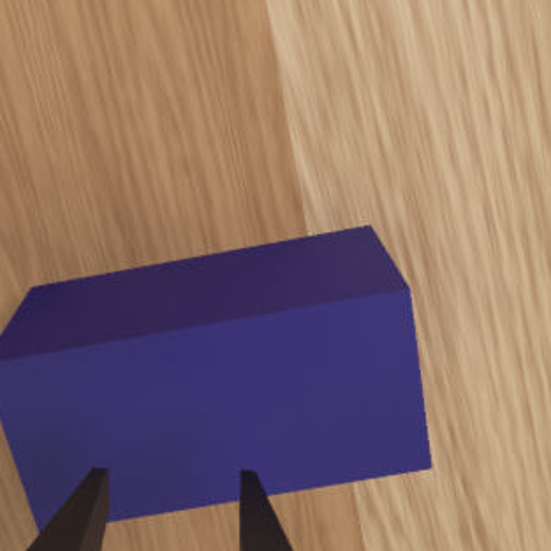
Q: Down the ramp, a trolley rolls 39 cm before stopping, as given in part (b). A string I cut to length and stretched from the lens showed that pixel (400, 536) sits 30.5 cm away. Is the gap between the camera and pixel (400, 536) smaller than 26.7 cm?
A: no
